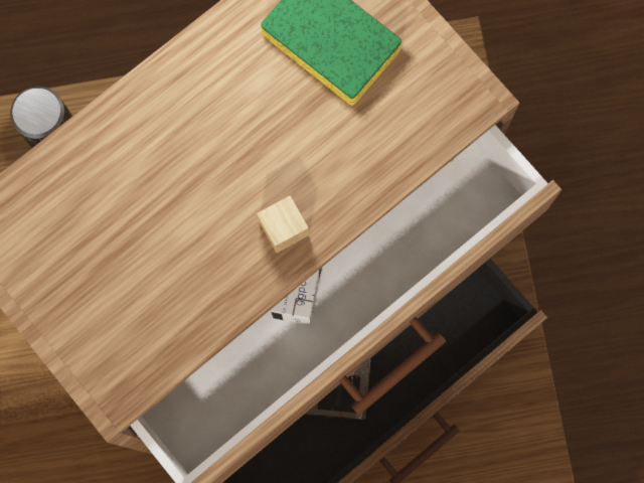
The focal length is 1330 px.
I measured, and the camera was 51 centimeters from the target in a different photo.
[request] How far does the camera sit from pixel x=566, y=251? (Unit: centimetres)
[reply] 241.9 centimeters
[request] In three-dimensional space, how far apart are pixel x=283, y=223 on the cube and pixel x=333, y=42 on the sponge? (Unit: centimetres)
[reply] 17.1 centimeters
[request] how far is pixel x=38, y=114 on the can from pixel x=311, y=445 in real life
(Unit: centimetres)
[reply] 52.4 centimeters
